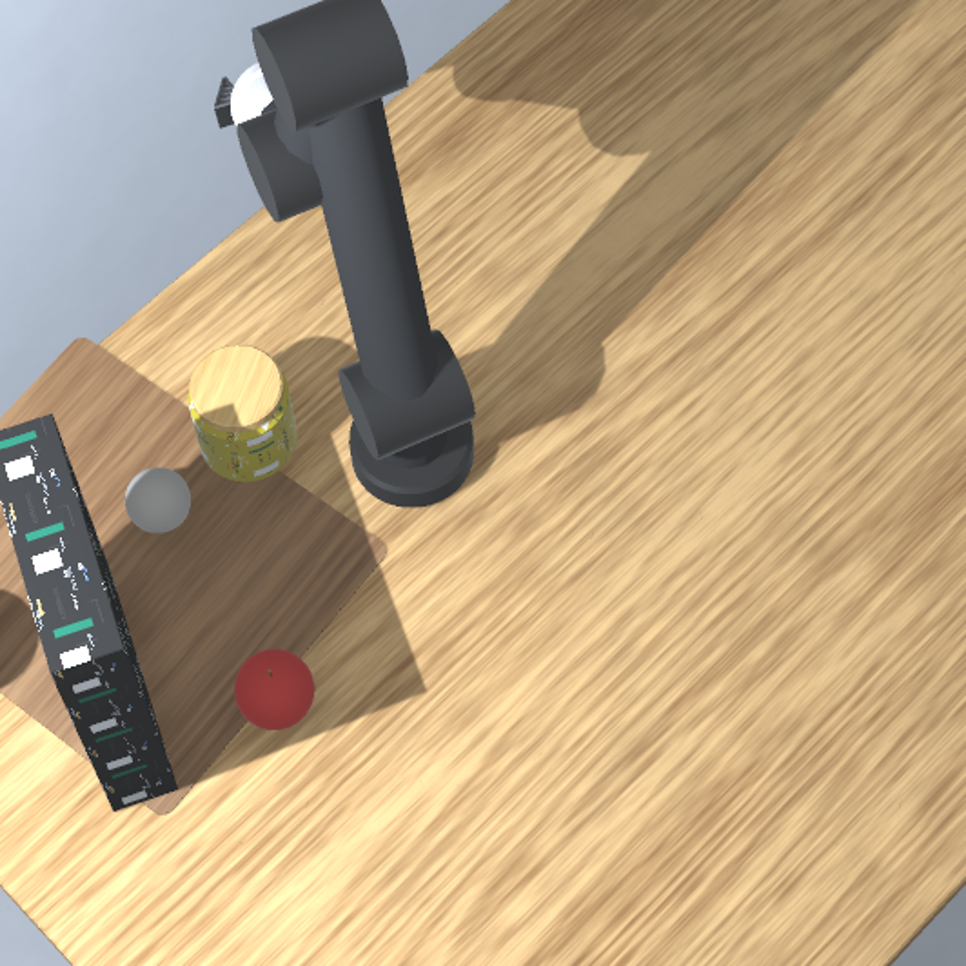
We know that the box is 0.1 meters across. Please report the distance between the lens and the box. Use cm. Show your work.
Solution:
True size = 10.0 cm (your figure)
Edge pixels: (37, 626), (119, 601)
Size in the image = sqrt((119 - 37)^2 + (626 - 601)^2) = 86 px
Focal length ≈ 2470 px
Depth = focal length * true size / size in the image = 2470 * 10.0 / 86 = 287.2 cm
